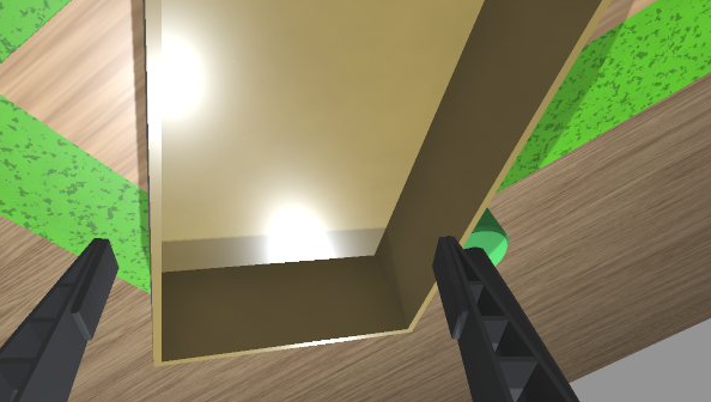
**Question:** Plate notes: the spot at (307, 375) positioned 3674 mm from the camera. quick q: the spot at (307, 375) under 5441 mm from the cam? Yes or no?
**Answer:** yes

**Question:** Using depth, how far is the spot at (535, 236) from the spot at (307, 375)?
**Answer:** 1879 mm

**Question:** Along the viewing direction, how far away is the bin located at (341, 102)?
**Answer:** 428 mm

